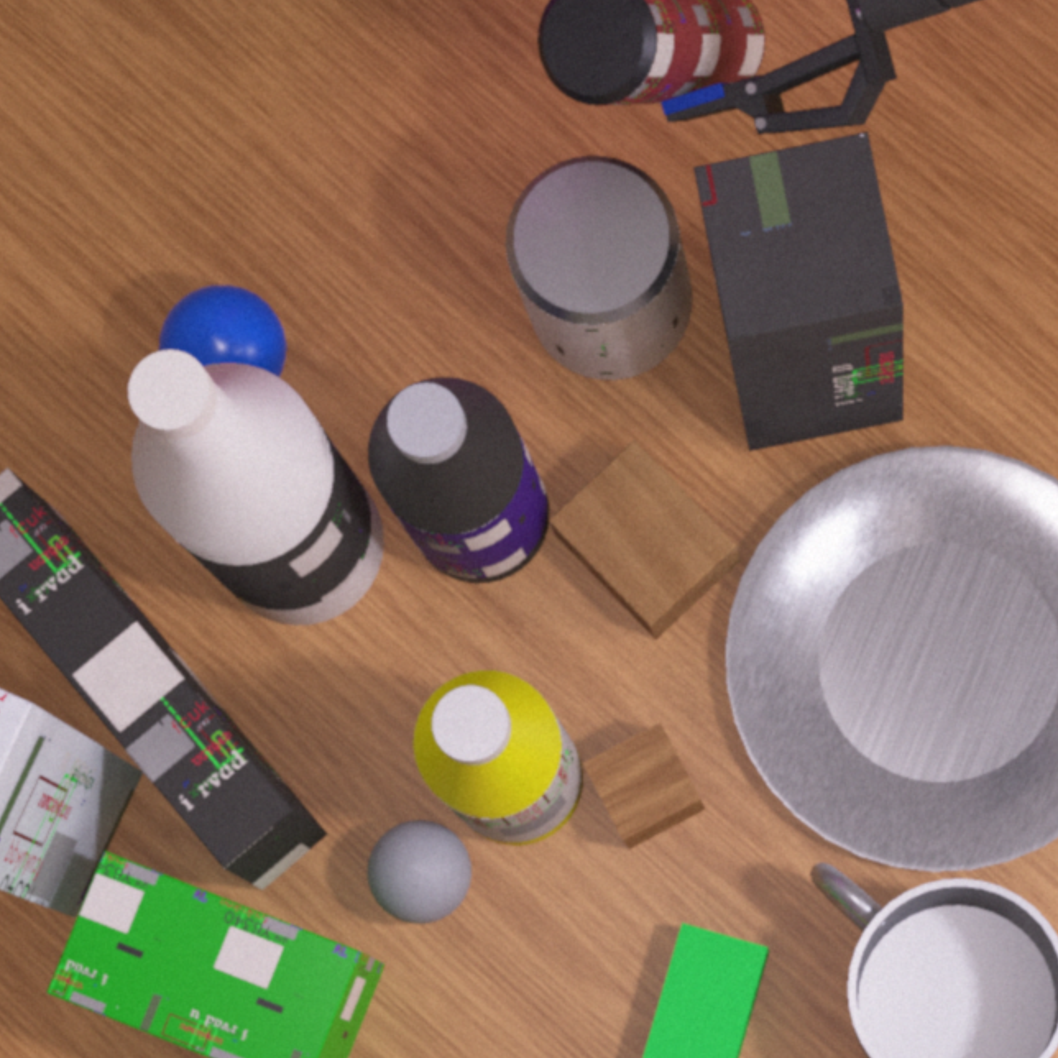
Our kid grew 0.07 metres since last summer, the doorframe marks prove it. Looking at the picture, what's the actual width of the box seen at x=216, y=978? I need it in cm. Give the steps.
Distance from the camera ≈ 154.4 cm
Edge pixels: (187, 1049), (244, 907)
Apparent size = √((244 - 187)² + (1049 - 907)²) = 153 px
Focal length ≈ 3660 px
Actual size = distance from the camera · apparent size / focal length = 154.4 · 153 / 3660 = 6.5 cm
